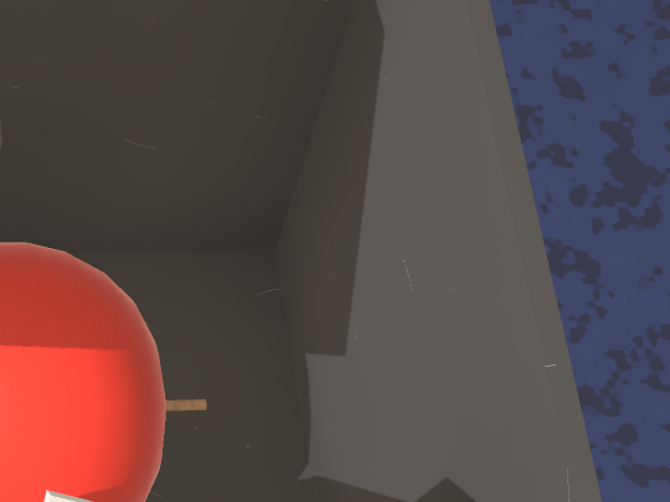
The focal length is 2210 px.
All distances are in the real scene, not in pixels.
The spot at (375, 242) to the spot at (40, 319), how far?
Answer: 7.5 centimeters
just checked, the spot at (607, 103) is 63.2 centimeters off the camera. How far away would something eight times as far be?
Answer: 505.6 centimeters
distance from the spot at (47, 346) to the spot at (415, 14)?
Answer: 10.3 centimeters
